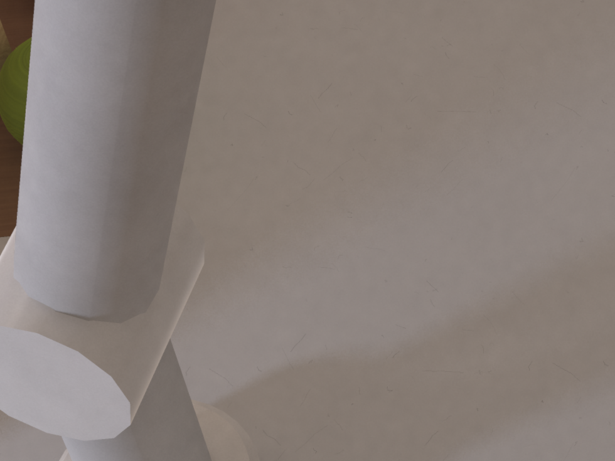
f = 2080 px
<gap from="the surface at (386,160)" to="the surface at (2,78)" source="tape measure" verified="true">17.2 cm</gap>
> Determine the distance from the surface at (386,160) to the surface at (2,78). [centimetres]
I get 17.2 cm.
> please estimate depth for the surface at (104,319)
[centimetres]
65.9 cm.
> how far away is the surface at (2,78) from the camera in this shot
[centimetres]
The depth is 91.2 cm.
